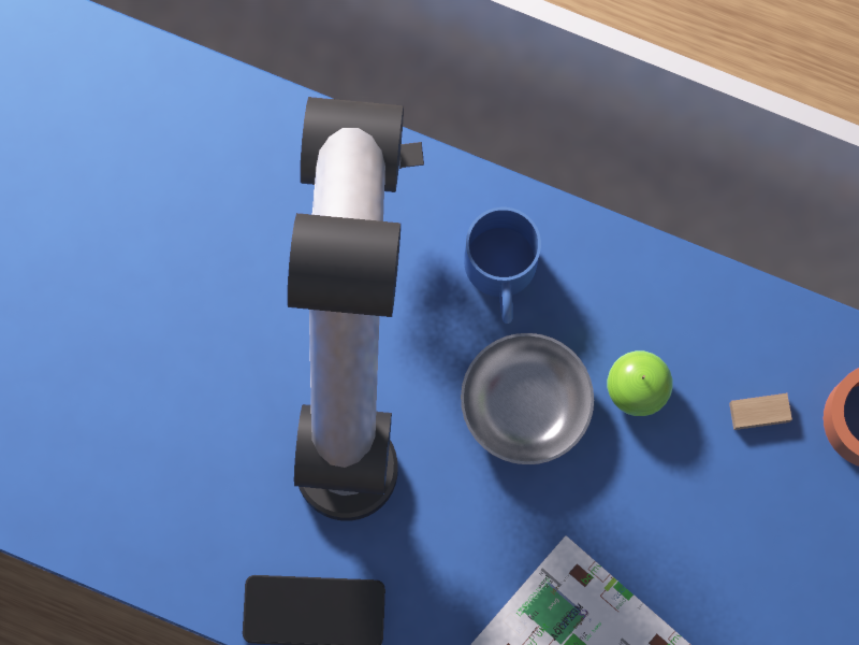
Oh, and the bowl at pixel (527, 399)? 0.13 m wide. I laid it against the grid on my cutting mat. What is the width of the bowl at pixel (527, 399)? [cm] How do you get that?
True size: about 13.0 cm (your figure)
Answer: 13.0 cm
